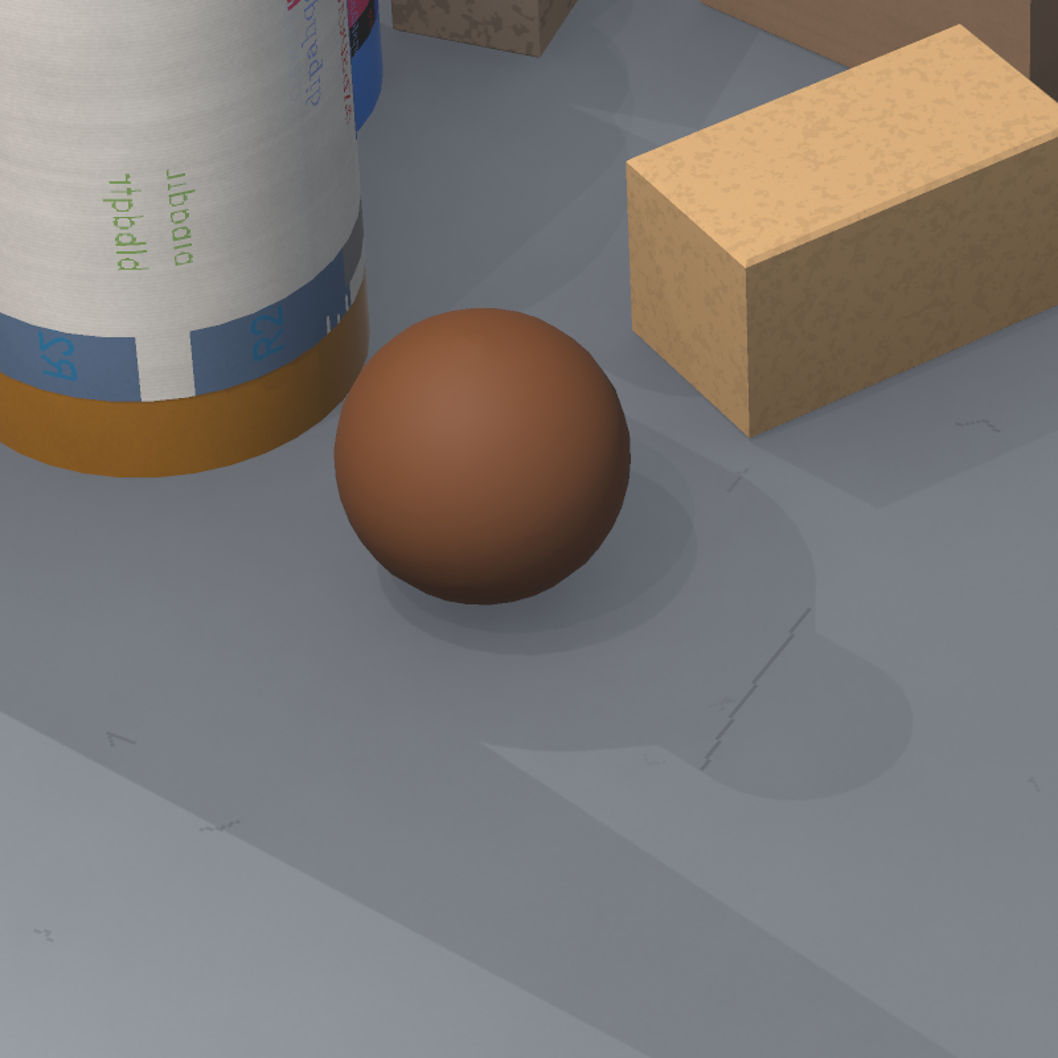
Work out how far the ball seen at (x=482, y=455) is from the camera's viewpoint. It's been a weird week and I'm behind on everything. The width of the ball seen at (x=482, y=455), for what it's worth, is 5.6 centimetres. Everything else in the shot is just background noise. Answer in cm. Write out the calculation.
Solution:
Actual span ≈ 5.6 cm (from the question)
Edge pixels: (333, 456), (630, 456)
Span in the image = 630 - 333 = 297 px
Focal length ≈ 6520 px
Distance from the camera = focal length × actual span / span in the image = 6520 × 5.6 / 297 = 122.9 cm
